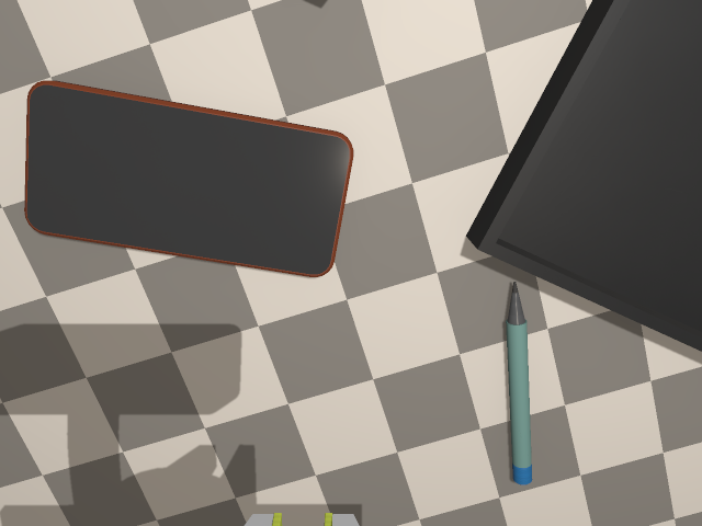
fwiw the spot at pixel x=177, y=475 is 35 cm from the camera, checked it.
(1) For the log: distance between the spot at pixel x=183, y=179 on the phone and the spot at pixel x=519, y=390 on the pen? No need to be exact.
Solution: 21 cm
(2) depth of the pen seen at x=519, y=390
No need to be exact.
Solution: 33 cm
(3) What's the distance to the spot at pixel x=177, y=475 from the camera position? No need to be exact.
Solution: 35 cm
